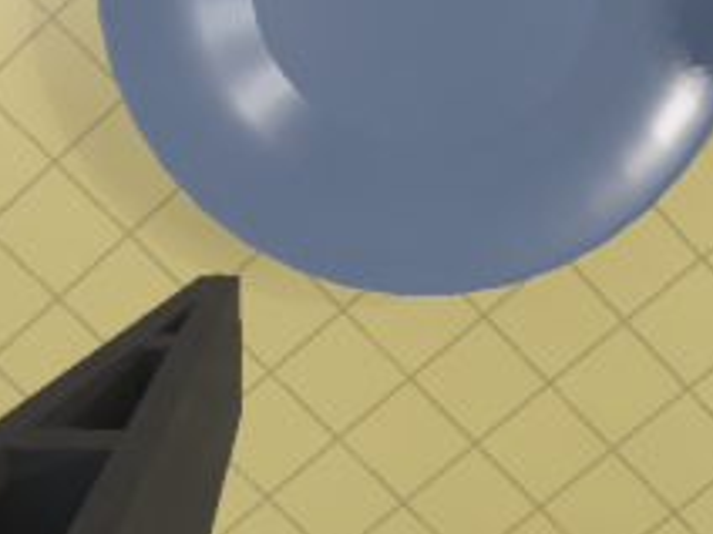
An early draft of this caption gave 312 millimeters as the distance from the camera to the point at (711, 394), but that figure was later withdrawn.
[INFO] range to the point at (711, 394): 363 millimeters.
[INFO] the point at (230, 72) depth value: 327 millimeters.
